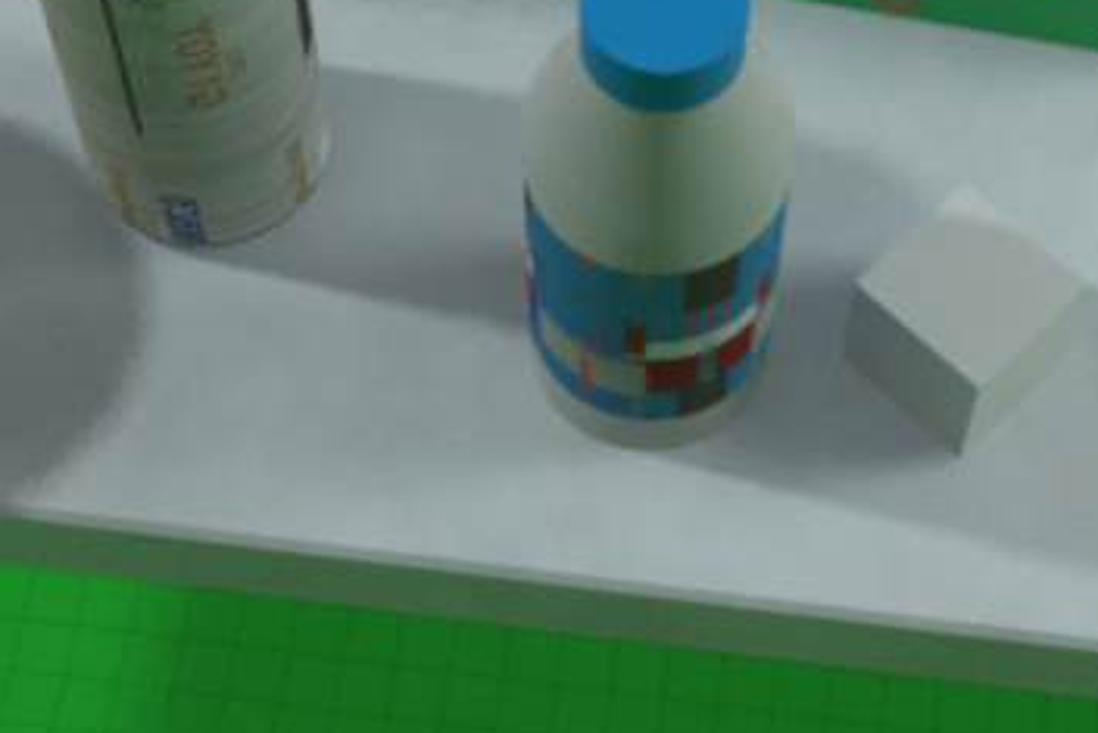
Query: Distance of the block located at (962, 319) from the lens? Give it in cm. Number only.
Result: 57.2
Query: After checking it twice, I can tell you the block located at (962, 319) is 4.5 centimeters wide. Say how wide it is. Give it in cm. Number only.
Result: 4.5
